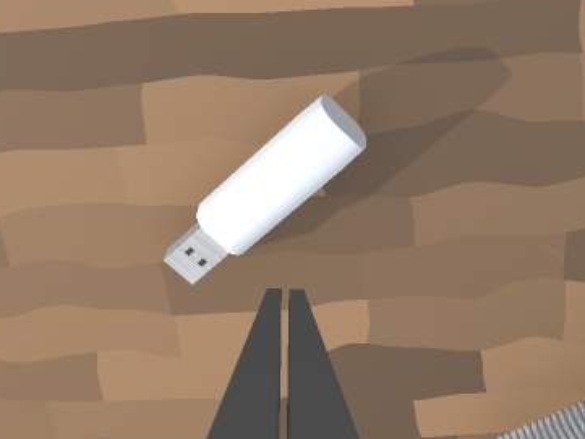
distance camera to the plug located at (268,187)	17.6 cm
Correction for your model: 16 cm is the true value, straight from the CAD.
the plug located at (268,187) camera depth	16 cm
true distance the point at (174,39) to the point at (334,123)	3.1 cm
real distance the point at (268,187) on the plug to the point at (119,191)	3.1 cm
